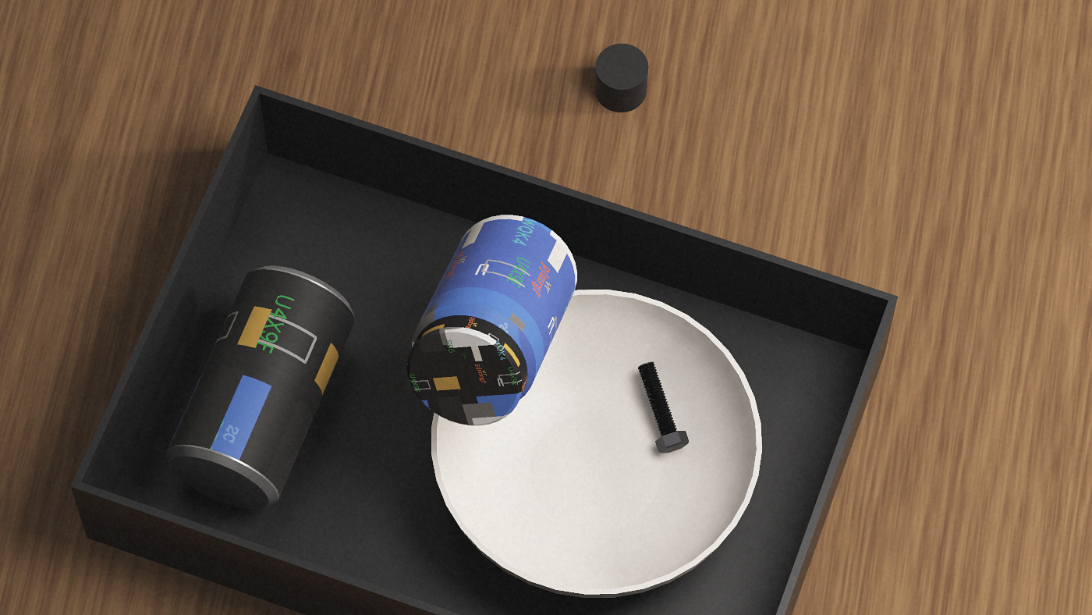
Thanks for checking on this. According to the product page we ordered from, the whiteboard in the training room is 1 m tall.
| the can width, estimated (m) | 0.07 |
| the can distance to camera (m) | 1.85 |
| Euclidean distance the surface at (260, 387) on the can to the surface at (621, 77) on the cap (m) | 0.3 |
